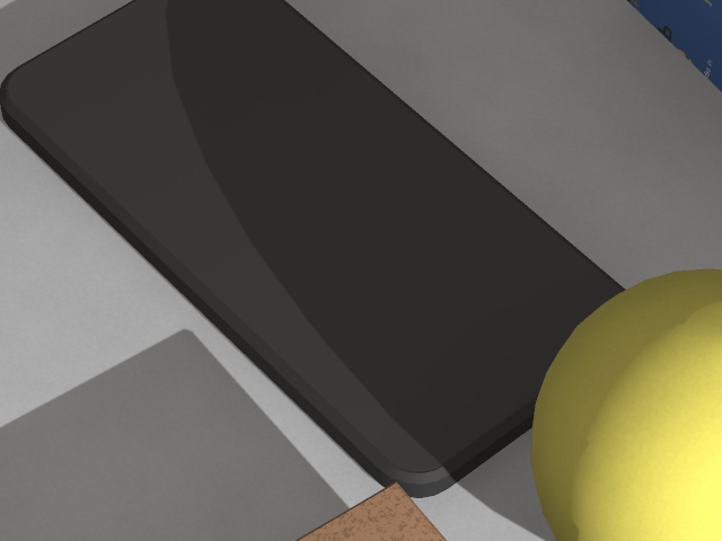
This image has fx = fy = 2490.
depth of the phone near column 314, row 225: 53 cm
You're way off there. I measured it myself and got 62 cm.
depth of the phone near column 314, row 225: 62 cm
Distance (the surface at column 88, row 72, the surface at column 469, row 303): 12 cm
